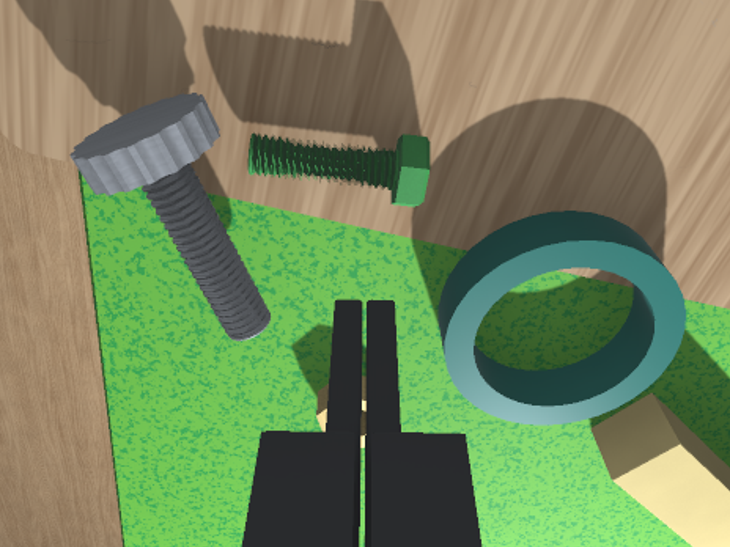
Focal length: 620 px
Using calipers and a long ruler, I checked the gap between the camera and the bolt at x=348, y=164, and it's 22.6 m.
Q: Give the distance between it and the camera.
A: Roughly 22.6 cm. The 22.6 m figure must have the wrong number or unit.
